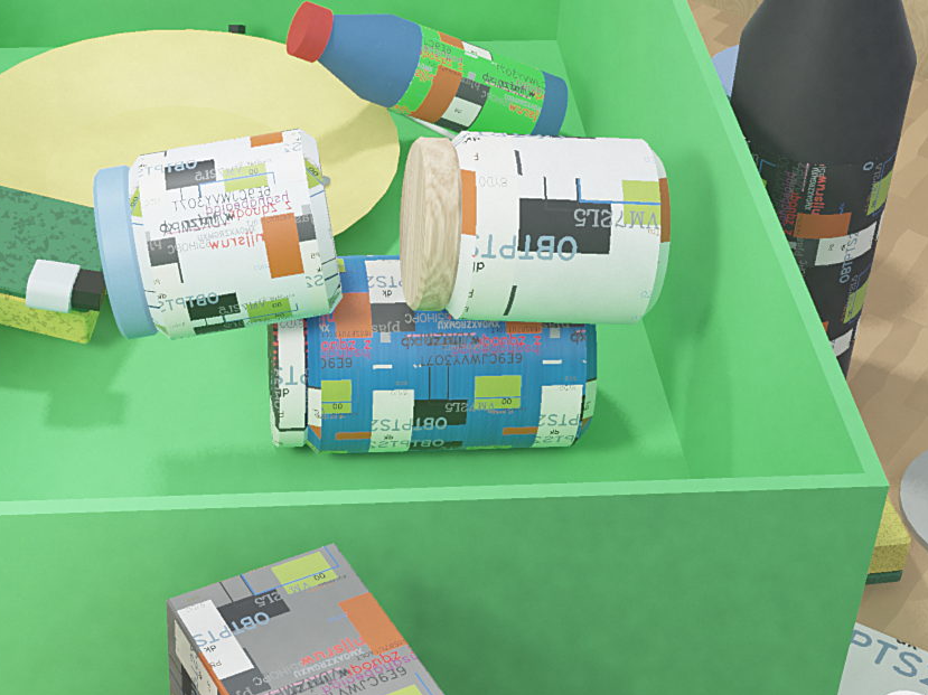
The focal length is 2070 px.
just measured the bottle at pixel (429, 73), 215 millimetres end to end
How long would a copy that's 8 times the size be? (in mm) 1720 millimetres
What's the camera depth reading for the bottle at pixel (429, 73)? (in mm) 1496 millimetres
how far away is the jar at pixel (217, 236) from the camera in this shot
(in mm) 1142 millimetres
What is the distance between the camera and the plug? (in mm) 1280 millimetres
